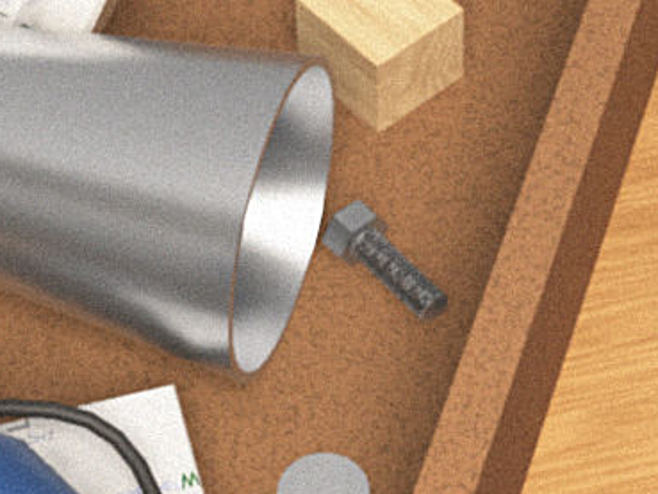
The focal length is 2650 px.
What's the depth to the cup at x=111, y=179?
67 cm
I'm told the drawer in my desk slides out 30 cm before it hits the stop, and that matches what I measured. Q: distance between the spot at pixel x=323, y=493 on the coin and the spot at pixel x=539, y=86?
15.6 cm
